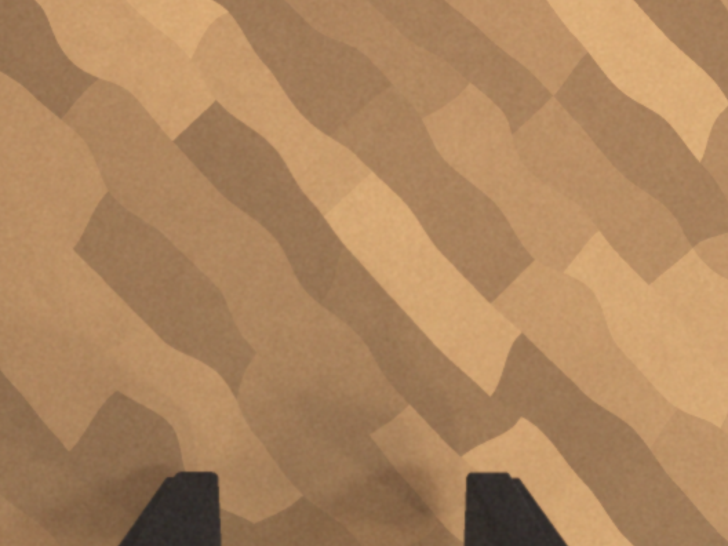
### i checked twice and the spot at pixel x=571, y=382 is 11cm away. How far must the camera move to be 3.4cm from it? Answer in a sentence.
It works out to 7.6cm.

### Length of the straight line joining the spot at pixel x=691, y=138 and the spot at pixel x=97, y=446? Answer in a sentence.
I get 13.1cm.

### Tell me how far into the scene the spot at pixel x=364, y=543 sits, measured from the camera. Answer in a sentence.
The depth is 10.3cm.

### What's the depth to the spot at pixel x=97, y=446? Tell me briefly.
9.9cm from the camera.

